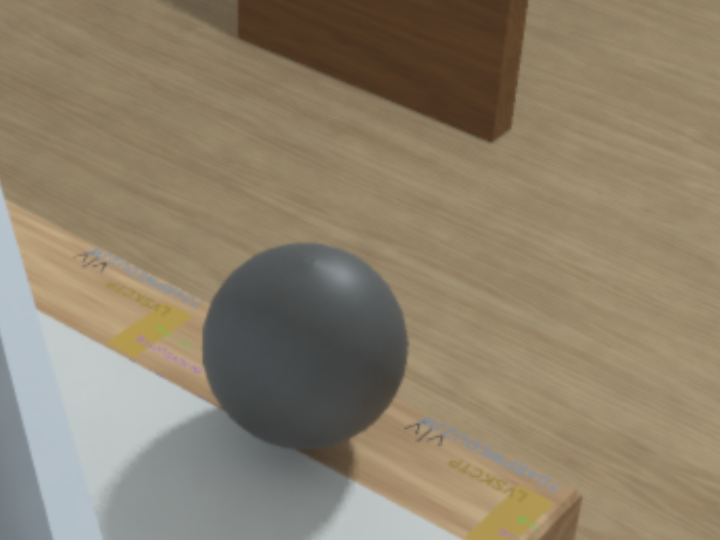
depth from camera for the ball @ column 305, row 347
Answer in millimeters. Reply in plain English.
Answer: The depth is 549 mm.
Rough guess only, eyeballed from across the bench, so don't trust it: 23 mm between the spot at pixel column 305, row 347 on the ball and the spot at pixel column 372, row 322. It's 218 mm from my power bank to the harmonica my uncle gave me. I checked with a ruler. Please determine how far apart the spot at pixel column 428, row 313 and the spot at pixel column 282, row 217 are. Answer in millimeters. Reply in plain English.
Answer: I'd say 232 mm.
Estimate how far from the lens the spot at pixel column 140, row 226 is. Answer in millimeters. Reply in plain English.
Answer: Looks like 2011 mm.
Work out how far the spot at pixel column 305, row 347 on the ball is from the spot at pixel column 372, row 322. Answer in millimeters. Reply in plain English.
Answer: It comes to 24 mm.
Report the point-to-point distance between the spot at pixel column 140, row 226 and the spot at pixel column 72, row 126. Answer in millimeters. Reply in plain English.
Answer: Estimated: 232 mm.
